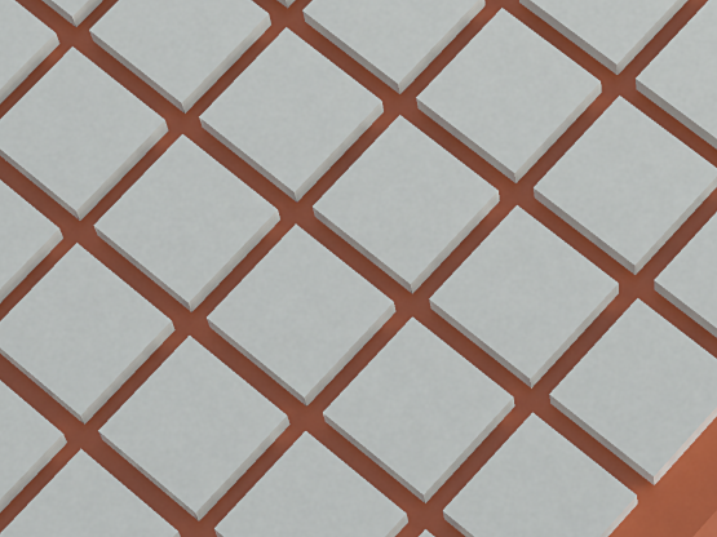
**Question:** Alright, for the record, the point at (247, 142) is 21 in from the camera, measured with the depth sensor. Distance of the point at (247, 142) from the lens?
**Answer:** 21 in

